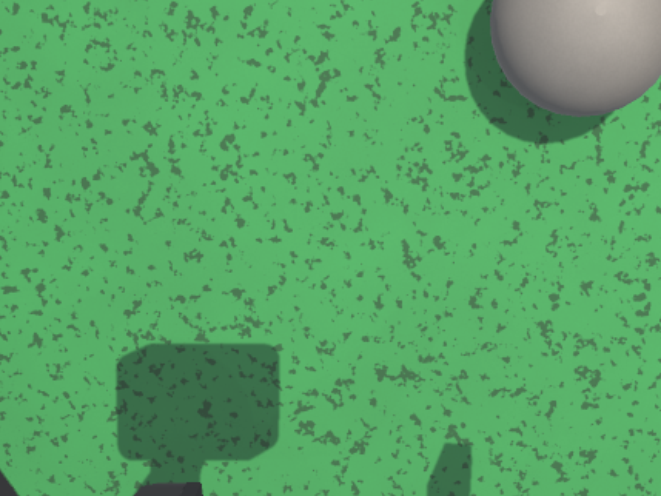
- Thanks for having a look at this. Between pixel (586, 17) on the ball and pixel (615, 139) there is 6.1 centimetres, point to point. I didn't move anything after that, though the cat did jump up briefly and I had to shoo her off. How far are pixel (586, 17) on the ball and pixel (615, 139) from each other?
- 6.1 centimetres.
